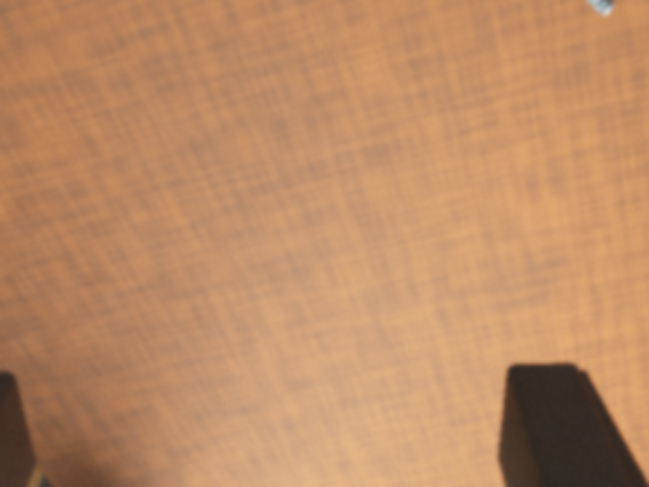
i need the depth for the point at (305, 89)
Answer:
about 11.8 in
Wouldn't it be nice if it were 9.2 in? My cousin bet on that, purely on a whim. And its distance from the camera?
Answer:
about 11.8 in
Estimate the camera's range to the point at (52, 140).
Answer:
about 12.3 in
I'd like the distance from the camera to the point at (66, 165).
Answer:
about 12.5 in
